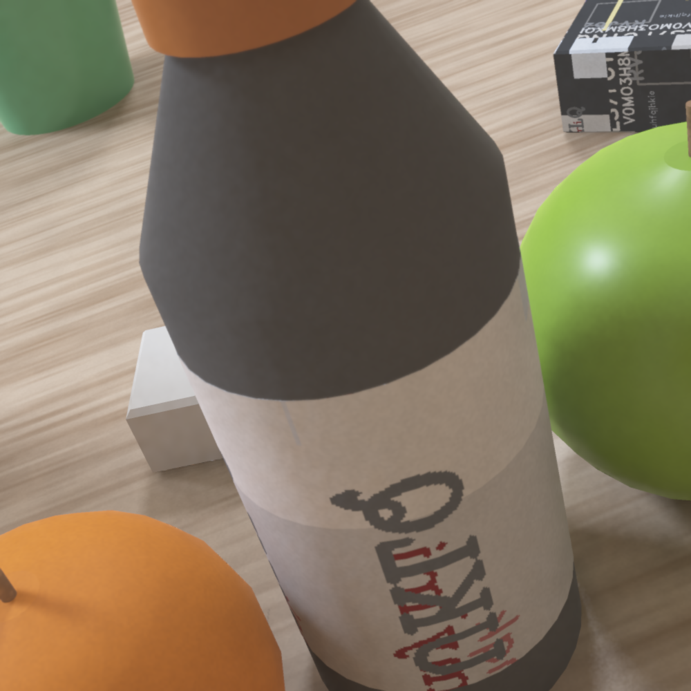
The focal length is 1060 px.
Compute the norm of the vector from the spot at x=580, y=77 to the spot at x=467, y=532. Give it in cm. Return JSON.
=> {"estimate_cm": 21.4}
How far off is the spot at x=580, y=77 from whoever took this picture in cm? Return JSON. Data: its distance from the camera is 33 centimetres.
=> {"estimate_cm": 33}
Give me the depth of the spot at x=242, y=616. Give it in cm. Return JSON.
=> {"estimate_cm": 16.7}
